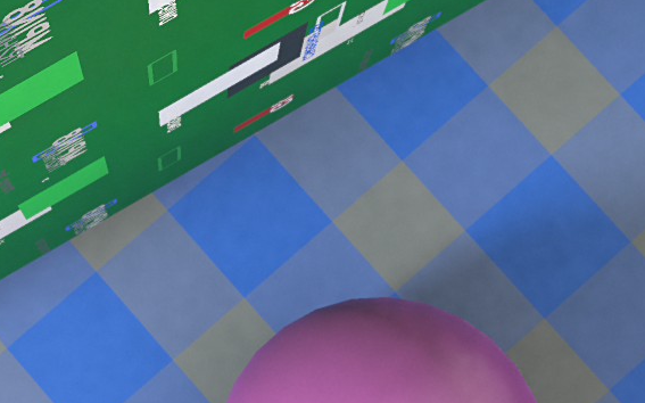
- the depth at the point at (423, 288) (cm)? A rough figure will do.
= 35
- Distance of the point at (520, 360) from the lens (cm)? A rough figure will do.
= 35
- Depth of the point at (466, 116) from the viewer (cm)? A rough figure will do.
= 36
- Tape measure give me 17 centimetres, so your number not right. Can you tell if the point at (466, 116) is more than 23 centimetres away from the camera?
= Nope
